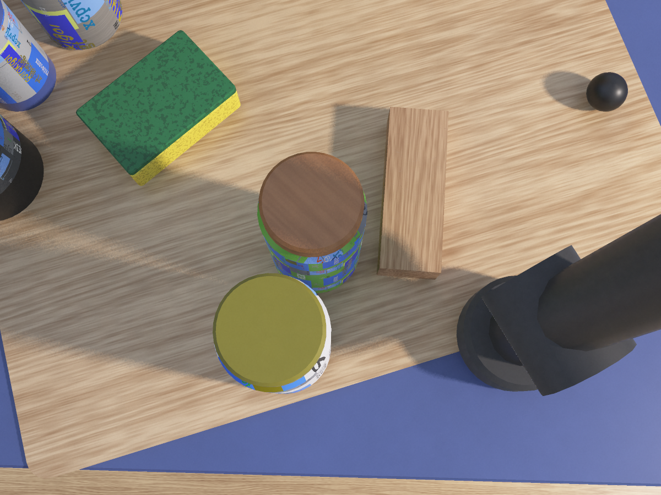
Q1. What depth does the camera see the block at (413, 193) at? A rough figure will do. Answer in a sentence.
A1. The block at (413, 193) has a depth from the camera of 20 in.

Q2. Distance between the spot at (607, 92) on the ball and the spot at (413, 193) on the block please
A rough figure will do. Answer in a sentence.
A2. In the real scene, the spot at (607, 92) on the ball and the spot at (413, 193) on the block are separated by 7 in, point to point.

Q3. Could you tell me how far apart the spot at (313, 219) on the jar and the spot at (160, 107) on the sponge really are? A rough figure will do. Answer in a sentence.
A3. The direct distance between the spot at (313, 219) on the jar and the spot at (160, 107) on the sponge works out to 8 in.

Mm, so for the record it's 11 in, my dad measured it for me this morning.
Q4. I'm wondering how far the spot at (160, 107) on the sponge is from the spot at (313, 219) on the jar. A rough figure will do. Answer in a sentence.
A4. The vector from the spot at (313, 219) on the jar to the spot at (160, 107) on the sponge has a length of 11 in.

